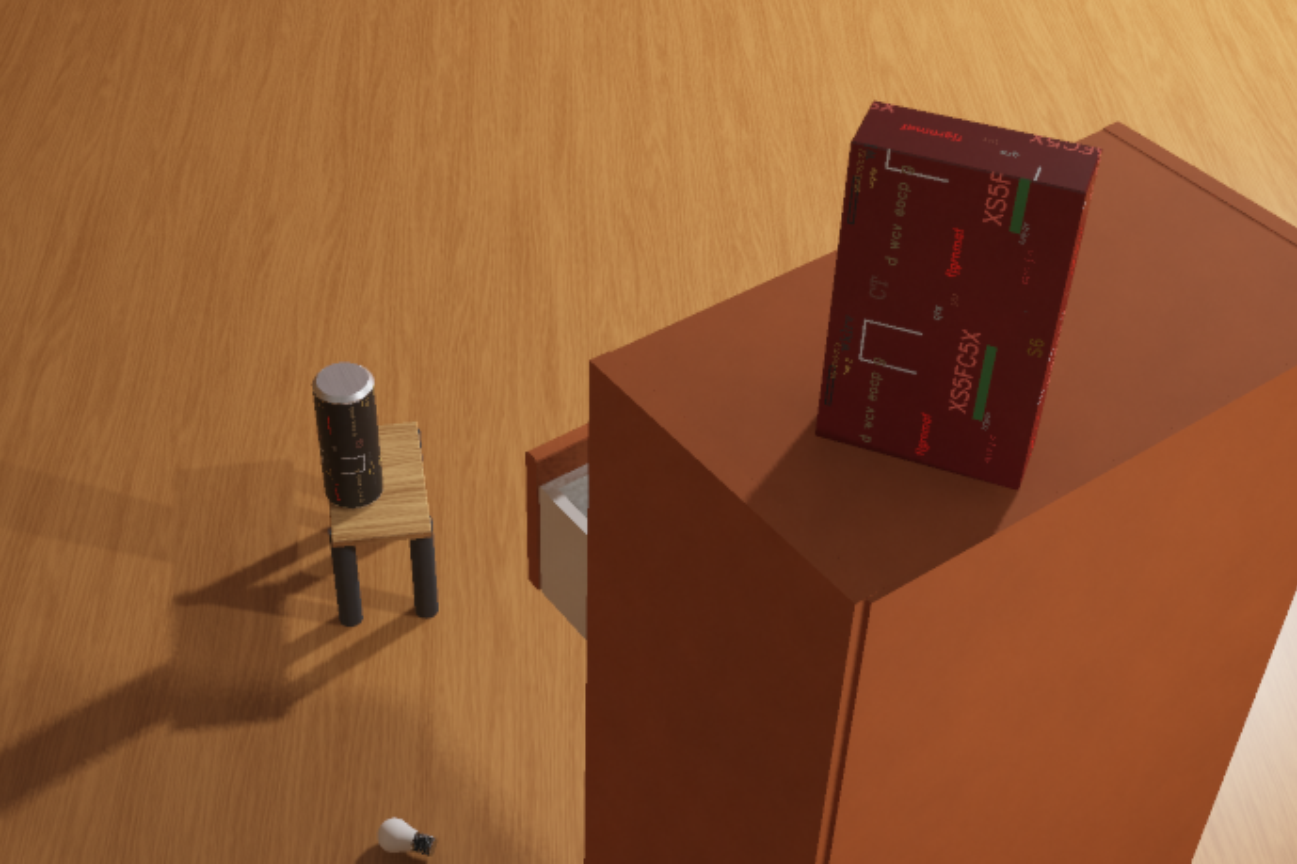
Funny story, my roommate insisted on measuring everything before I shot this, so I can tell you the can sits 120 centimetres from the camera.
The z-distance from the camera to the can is 120 centimetres.
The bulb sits 114 centimetres from the camera.
